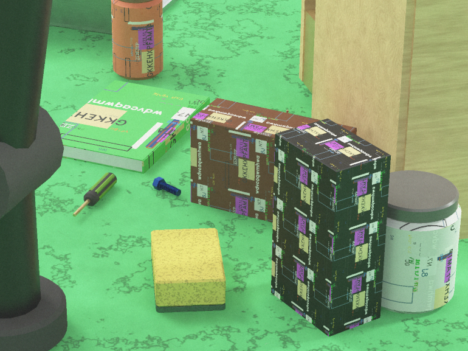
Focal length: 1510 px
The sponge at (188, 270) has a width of 0.07 meters.
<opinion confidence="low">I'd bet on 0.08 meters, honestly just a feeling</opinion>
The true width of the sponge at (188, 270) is 0.07 meters.
